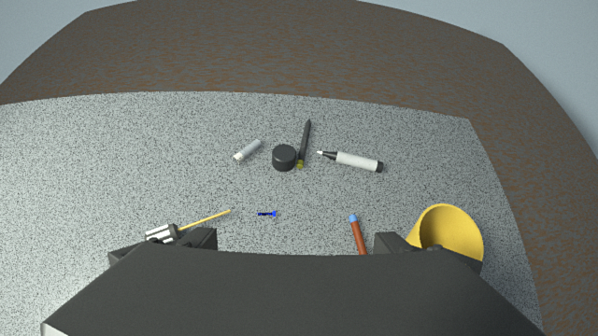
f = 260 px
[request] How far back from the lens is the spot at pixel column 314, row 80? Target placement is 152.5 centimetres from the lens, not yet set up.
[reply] About 207.3 centimetres.
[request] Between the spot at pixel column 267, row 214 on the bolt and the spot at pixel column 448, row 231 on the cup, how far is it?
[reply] About 22.6 centimetres.
